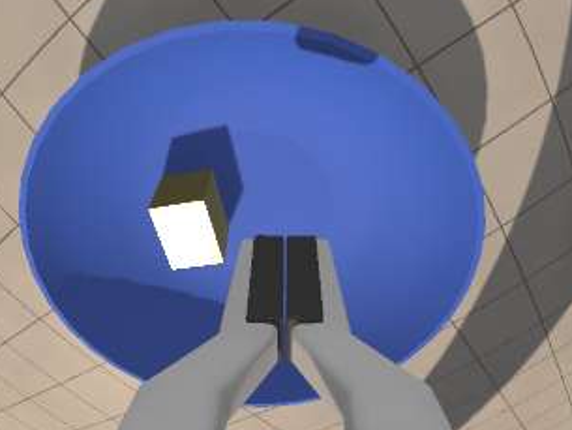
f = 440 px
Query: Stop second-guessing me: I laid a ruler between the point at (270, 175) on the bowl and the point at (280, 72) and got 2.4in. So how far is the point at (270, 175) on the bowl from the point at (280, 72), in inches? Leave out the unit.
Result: 2.4
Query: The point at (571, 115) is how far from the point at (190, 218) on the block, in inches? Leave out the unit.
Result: 8.5
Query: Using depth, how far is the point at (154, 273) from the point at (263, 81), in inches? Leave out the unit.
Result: 5
